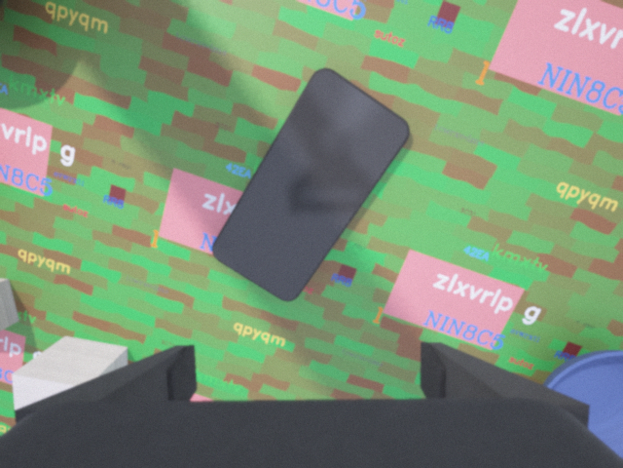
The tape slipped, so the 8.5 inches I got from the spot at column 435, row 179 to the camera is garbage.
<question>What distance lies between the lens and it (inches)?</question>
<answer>9.2 inches</answer>
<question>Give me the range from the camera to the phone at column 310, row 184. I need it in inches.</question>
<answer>9.1 inches</answer>
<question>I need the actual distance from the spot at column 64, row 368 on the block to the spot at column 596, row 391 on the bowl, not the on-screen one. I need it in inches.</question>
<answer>15.4 inches</answer>
